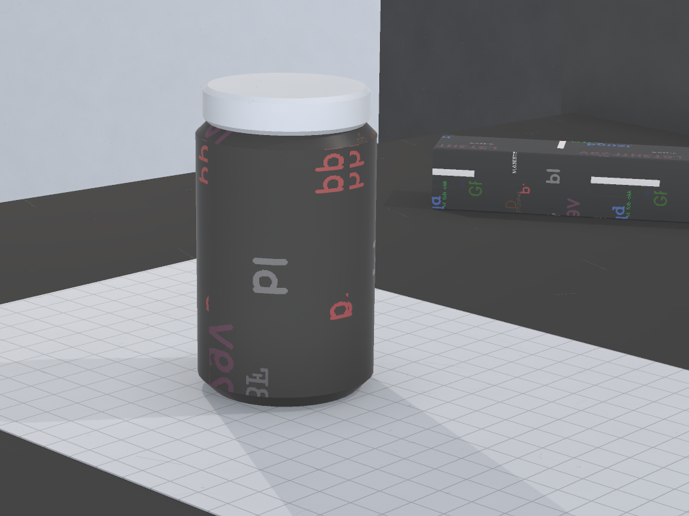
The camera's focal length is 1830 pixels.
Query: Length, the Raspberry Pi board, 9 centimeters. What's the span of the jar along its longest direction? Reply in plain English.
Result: 13.9 centimeters end to end.
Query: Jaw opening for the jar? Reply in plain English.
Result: Maybe 7.3 centimeters.
